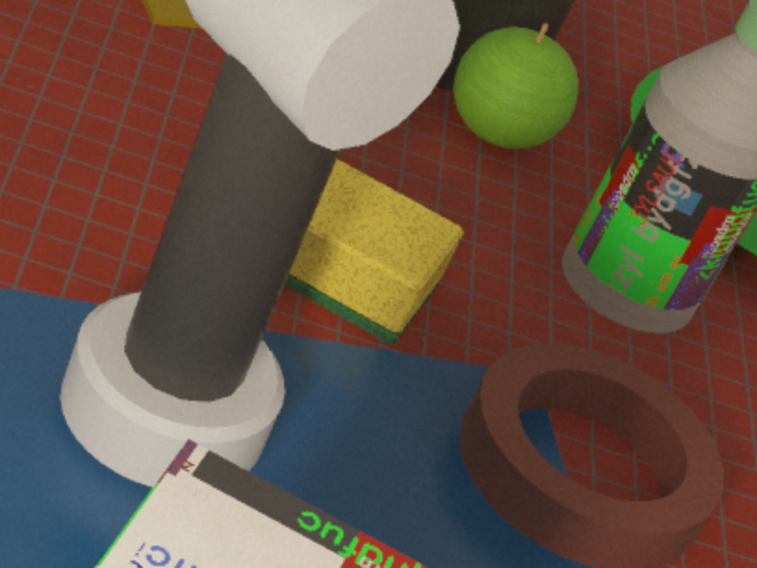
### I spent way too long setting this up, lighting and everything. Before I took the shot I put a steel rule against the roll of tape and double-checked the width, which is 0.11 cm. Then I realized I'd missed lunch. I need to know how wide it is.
0.11 cm can't be right. It looks like about 0.106 meters.

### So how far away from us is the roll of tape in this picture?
0.755 meters

